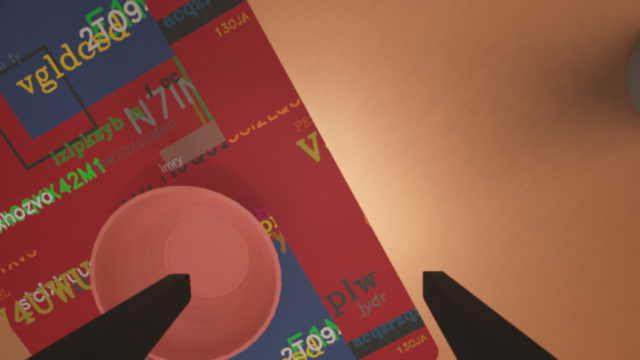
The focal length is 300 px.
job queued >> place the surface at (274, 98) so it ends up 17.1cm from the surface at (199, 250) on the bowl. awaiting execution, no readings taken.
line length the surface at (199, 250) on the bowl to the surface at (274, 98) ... 13.1cm
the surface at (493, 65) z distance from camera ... 22.1cm
